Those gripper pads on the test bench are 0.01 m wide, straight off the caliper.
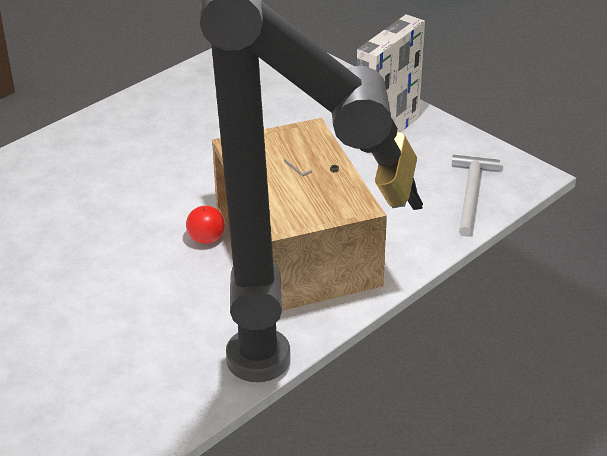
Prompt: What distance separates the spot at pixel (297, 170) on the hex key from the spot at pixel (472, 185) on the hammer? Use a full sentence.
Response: The straight-line distance between the spot at pixel (297, 170) on the hex key and the spot at pixel (472, 185) on the hammer is 0.46 m.

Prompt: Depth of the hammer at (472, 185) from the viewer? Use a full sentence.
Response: The scene depth at the hammer at (472, 185) is 2.69 m.

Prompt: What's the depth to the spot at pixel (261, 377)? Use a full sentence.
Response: The spot at pixel (261, 377) sits 2.23 m from the camera.

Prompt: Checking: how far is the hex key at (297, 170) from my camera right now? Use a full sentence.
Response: The z-distance from the camera to the hex key at (297, 170) is 2.45 m.

